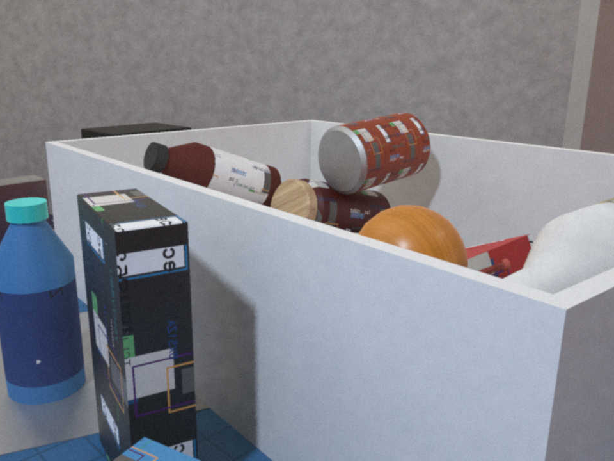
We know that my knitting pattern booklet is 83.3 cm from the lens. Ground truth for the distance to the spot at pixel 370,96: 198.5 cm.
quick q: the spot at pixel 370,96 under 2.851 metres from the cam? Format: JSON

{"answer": true}

